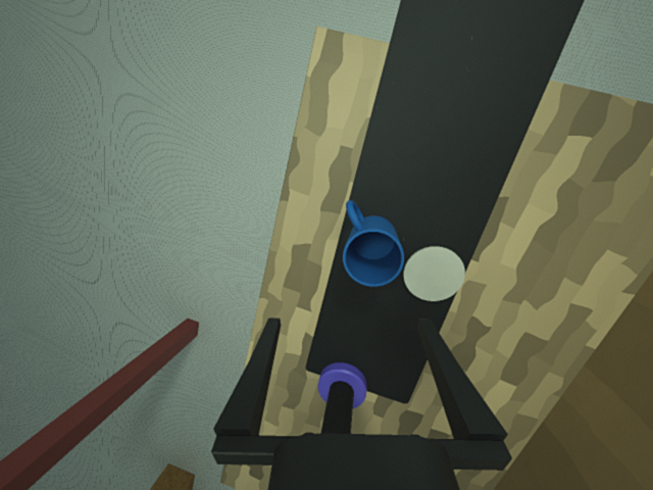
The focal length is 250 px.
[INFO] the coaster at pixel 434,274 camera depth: 39.3 centimetres
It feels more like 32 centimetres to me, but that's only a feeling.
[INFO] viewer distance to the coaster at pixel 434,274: 39.3 centimetres
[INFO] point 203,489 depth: 188.6 centimetres
